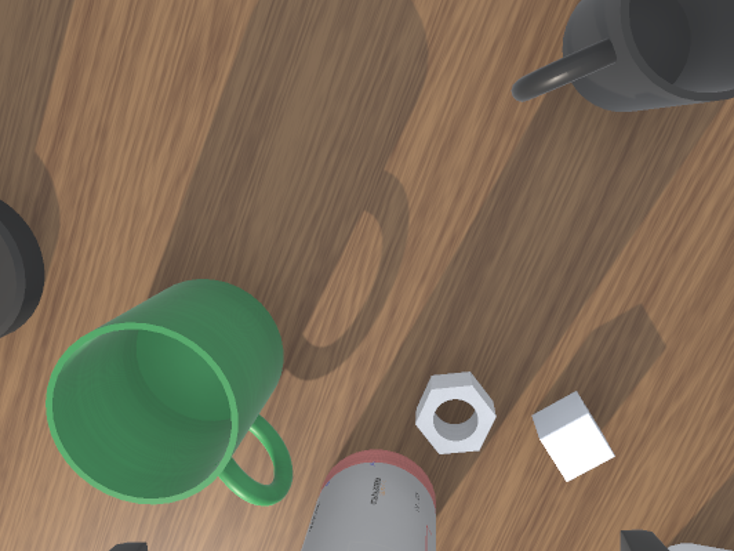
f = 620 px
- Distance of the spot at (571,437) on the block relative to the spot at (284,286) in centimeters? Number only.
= 17.6
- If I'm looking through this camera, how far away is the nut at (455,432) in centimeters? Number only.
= 35.2
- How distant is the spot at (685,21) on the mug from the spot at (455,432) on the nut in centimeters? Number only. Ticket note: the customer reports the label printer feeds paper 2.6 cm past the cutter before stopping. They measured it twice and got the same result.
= 24.8
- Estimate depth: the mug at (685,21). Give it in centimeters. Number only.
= 29.7
